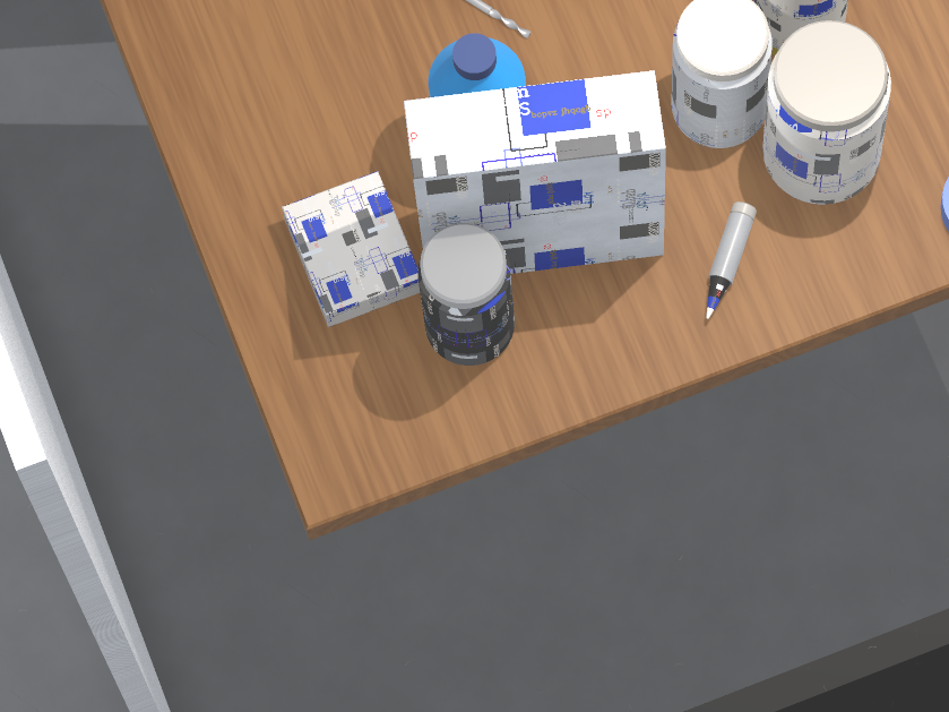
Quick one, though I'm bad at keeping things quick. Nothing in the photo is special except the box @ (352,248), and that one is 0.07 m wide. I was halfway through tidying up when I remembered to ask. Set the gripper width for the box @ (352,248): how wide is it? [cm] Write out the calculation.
True size = 7.0 cm (as stated)
There's nothing to calculate: the width is 7.0 cm.
